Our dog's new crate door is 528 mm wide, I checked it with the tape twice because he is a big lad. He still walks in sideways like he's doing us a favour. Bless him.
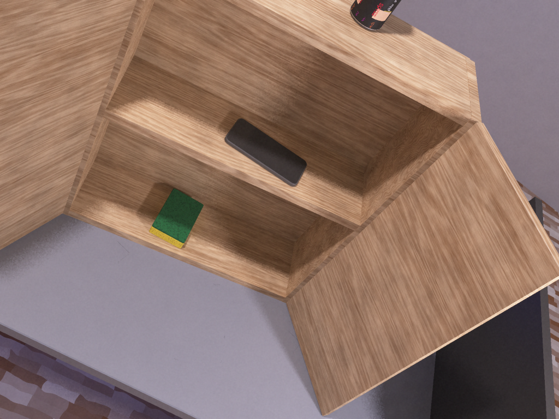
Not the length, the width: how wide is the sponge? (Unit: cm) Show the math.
Depth ≈ 122.7 cm
Edges: (161, 209), (192, 227)
Span in pixels = √((192 − 161)² + (227 − 209)²) = 36 px
Focal length ≈ 600 px
Physical span = depth × span in pixels ÷ focal length = 122.7 × 36 ÷ 600 = 7.4 cm
